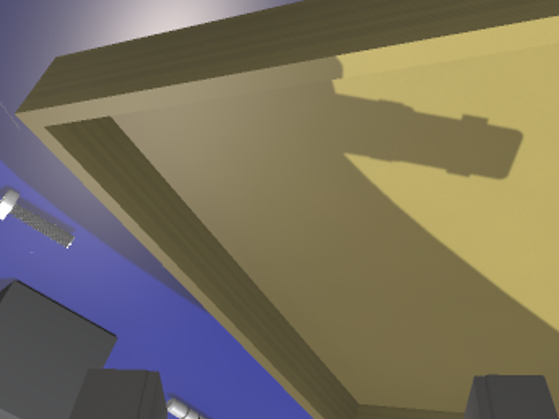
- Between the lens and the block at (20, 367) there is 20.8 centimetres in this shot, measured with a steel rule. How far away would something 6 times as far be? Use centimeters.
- That would be 124.8 centimeters.
